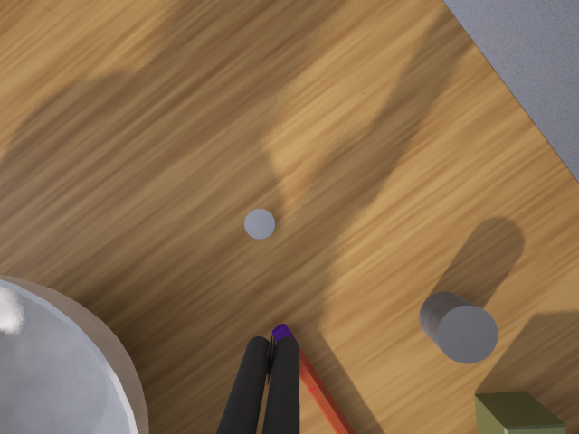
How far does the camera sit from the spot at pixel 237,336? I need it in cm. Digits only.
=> 19.5
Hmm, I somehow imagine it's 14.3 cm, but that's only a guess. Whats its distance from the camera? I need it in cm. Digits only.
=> 19.5
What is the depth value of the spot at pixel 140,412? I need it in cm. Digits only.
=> 14.6
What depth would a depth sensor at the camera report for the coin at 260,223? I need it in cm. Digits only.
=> 19
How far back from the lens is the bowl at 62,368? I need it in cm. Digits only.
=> 19.7
